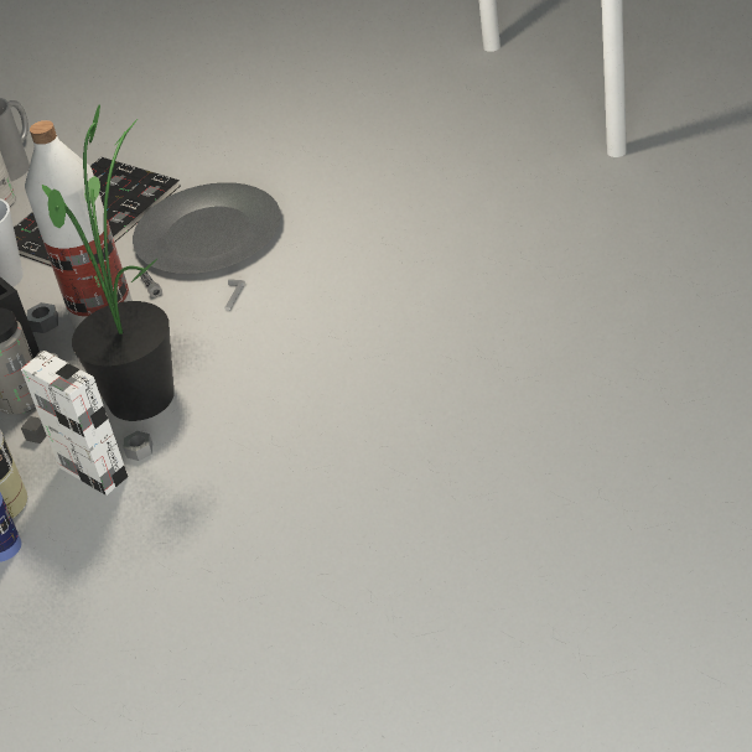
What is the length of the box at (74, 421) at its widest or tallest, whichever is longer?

0.2 m

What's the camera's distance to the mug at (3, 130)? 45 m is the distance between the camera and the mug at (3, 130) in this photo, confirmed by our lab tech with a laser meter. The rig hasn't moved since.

That 45 m doesn't fit this picture. I'd estimate 2.3 m.

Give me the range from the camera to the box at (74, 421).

1.7 m

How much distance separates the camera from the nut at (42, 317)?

2 m

